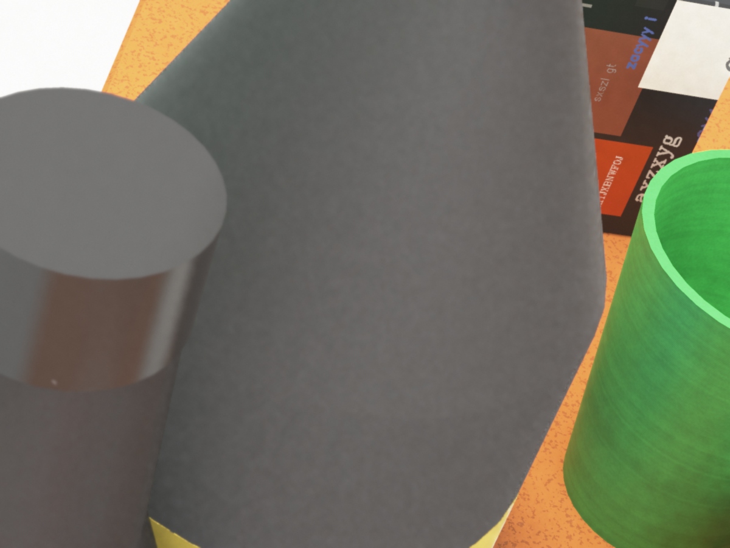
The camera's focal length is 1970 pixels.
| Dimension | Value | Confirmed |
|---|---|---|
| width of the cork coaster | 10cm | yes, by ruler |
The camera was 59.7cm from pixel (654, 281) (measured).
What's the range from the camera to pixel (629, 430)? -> approx. 63.2cm
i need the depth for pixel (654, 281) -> 59.7cm
